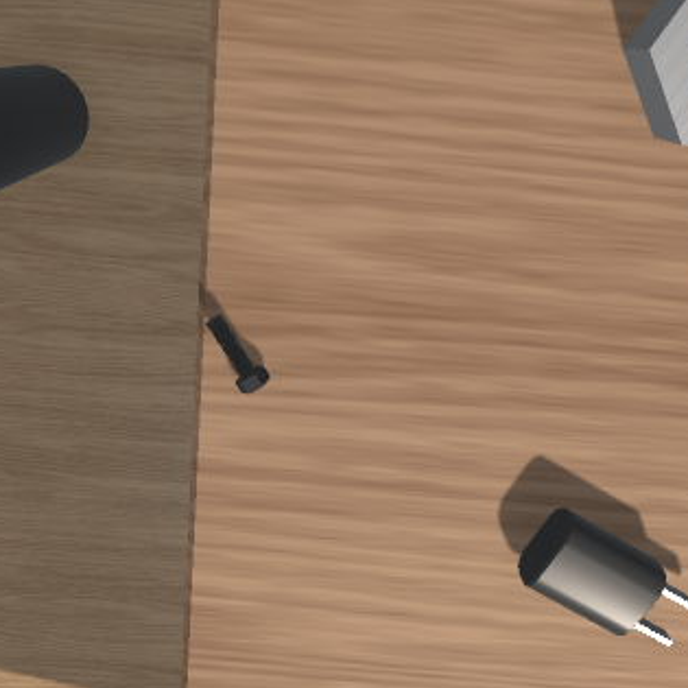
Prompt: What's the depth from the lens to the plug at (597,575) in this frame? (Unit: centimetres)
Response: 26.2

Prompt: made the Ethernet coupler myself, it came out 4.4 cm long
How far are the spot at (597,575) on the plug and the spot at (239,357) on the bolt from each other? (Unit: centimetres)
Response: 11.3

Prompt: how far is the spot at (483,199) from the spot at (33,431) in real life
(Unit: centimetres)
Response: 88.2

